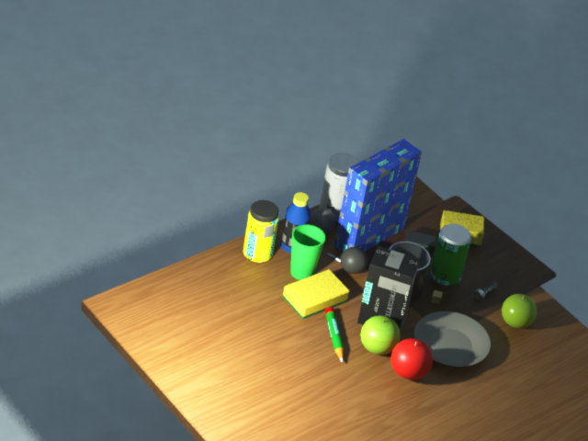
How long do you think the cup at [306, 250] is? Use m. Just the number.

0.11

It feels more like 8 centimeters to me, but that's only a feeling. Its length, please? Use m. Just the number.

0.11

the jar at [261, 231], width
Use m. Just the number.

0.06

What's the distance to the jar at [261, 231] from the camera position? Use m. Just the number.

3.68

